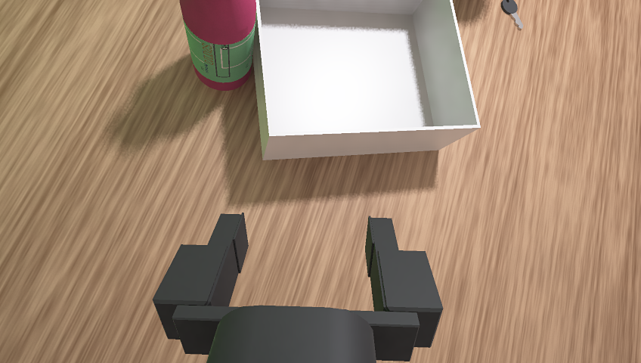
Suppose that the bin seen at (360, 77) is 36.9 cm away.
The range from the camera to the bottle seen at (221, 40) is 25.8 cm.
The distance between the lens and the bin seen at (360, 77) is 36.9 cm.
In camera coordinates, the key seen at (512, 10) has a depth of 44.2 cm.
